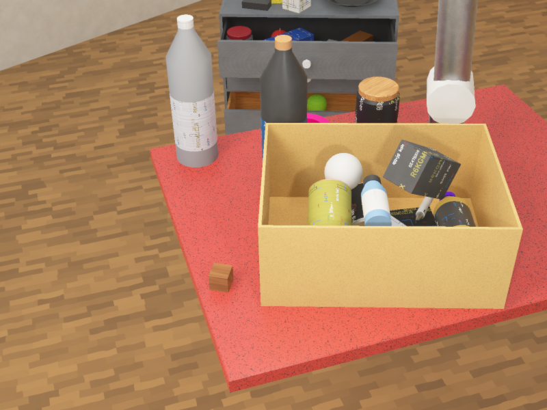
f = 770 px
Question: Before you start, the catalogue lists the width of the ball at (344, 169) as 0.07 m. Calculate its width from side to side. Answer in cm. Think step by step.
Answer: Physical span = 7.0 cm, as given
So the width is 7.0 cm.
